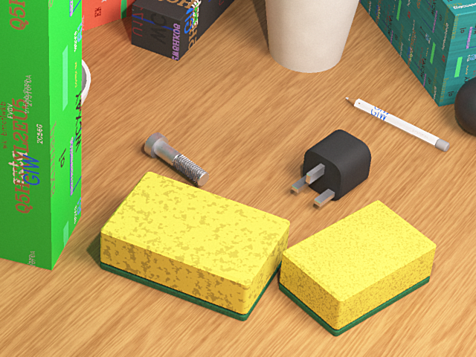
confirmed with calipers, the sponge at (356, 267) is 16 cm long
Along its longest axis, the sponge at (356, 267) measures 16 cm.
